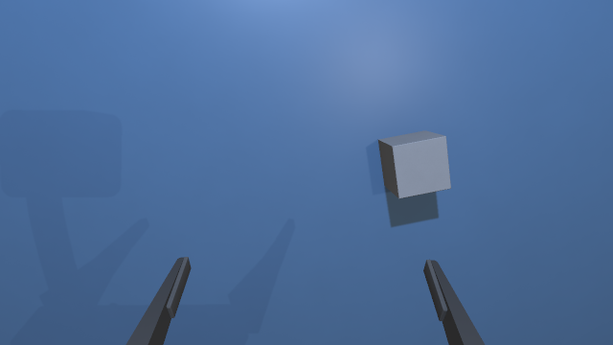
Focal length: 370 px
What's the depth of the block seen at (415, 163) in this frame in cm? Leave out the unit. 26.3
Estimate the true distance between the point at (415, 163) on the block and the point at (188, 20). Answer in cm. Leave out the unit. 19.4
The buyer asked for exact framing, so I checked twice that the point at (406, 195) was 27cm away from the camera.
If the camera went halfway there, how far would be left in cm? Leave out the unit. 13.5
